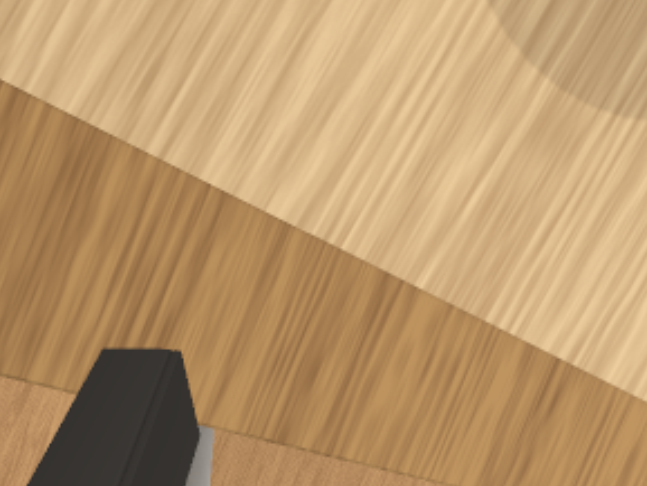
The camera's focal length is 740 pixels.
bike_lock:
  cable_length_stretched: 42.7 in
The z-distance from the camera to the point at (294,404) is 8.5 in.
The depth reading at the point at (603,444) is 9.1 in.
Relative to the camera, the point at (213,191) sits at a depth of 7.7 in.
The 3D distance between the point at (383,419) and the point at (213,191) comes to 3.2 in.
